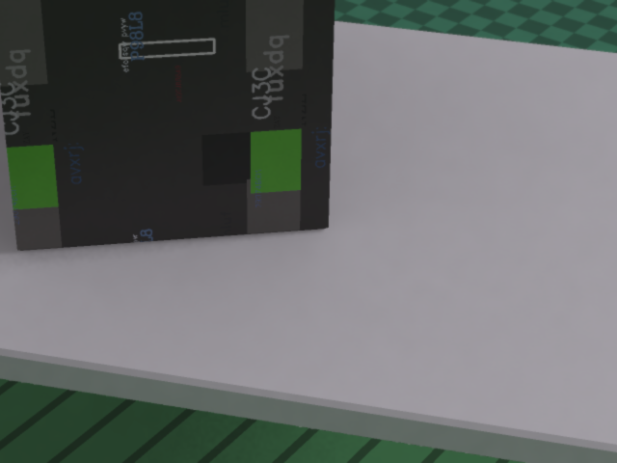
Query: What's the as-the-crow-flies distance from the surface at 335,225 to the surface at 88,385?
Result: 0.071 metres
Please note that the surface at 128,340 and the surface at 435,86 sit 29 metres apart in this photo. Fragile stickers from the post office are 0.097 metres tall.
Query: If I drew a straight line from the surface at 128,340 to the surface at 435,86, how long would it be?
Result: That 29 metres doesn't fit this picture. I'd estimate 0.127 metres.
